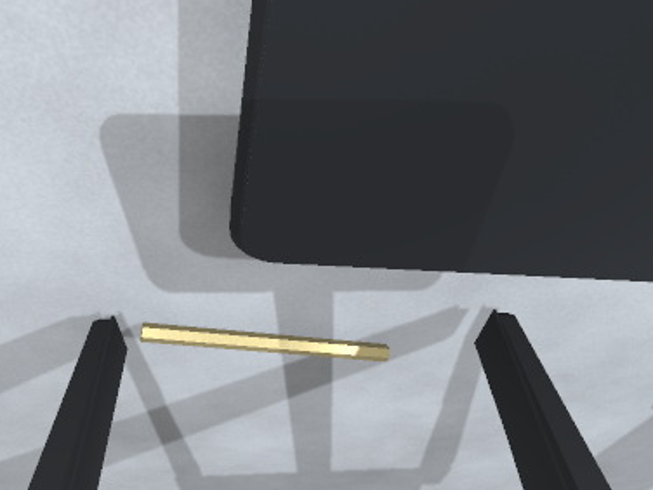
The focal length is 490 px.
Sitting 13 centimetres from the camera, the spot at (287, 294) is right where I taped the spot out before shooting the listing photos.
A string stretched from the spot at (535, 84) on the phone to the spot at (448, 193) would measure 2.5 centimetres.
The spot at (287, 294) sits 13 centimetres from the camera.
